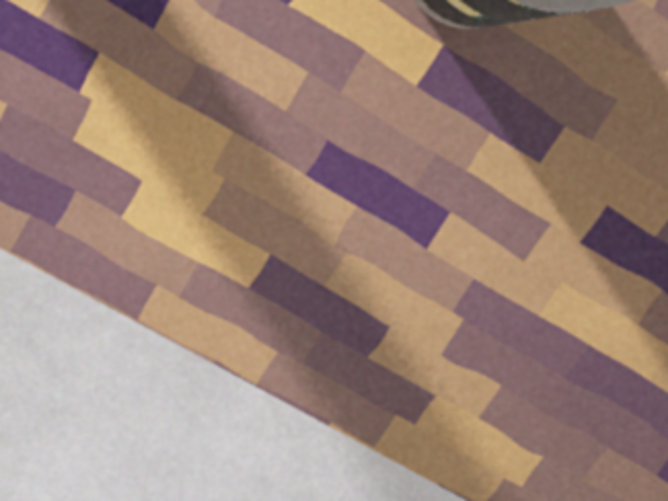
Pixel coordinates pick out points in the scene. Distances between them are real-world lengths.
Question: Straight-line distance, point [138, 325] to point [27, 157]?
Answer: Just about 10cm.

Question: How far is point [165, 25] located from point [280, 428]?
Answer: About 21.3cm, straight-line.

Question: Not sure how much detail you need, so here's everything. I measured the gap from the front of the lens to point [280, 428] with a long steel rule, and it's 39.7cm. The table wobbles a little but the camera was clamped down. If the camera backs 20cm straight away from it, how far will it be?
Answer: That would be 59.7cm.

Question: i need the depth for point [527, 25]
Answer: The camera is 35.6cm from point [527, 25].

